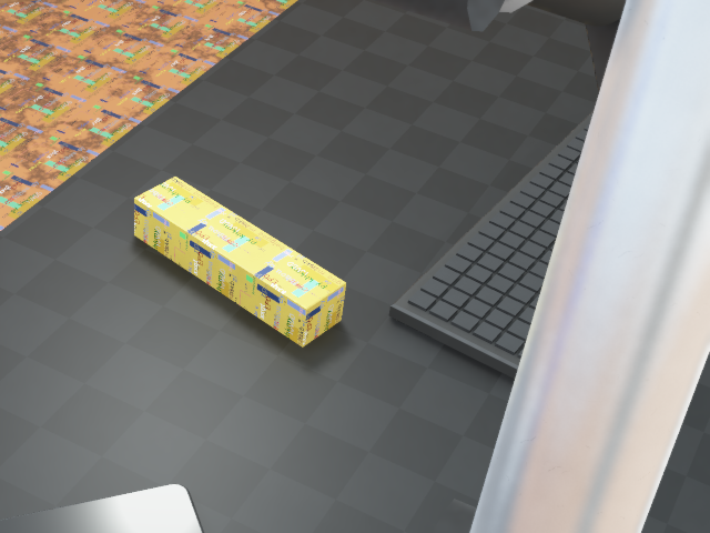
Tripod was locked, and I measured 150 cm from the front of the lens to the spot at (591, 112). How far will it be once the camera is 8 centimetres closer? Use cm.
142 centimetres
